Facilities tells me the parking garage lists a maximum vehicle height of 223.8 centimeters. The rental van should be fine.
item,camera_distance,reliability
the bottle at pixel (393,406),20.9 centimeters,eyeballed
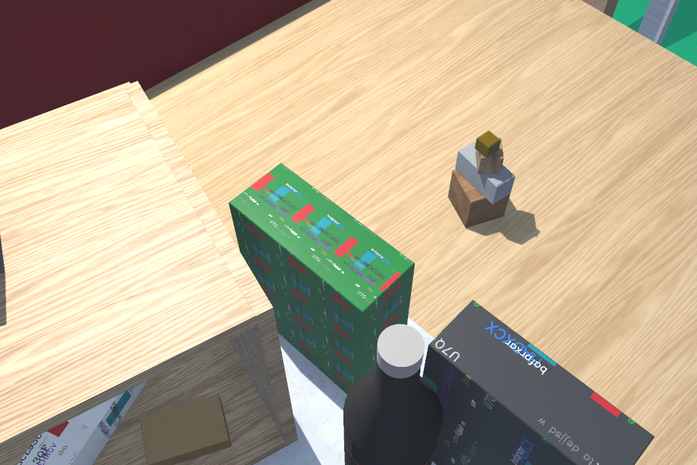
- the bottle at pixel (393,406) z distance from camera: 49 centimeters
